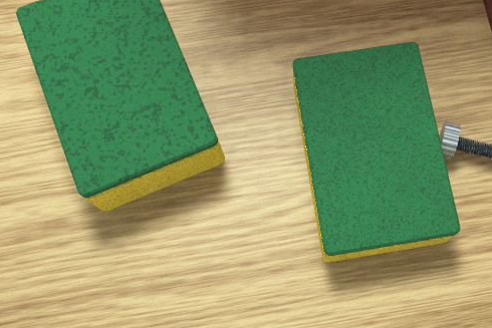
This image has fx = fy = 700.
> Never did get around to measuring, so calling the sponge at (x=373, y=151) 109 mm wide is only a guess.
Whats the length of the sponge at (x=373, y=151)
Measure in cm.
Around 10.3 centimeters
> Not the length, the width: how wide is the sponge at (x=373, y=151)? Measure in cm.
Around 6.6 centimeters
